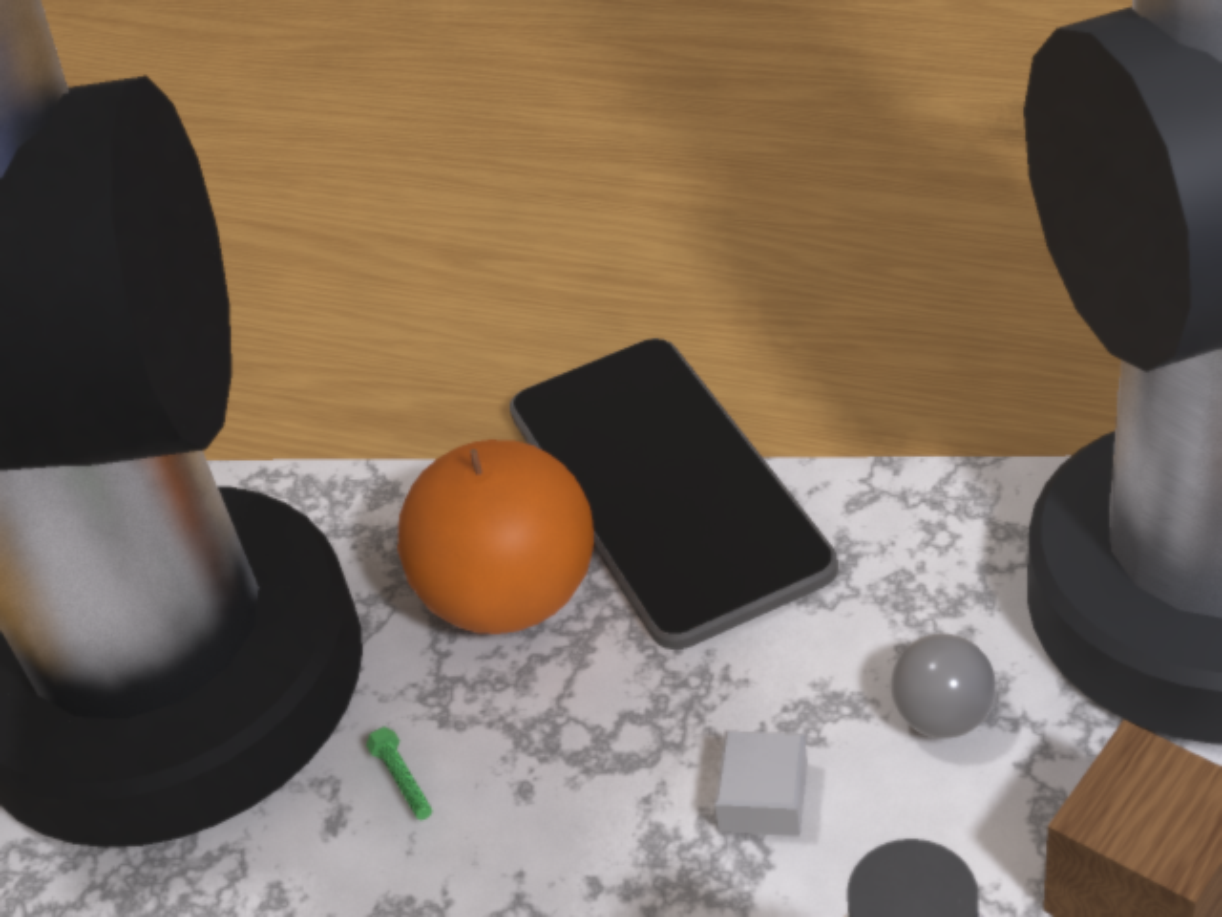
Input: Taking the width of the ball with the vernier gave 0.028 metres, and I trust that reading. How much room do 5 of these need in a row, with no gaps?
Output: 0.14 metres
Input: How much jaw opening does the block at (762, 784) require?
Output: approximately 0.023 metres
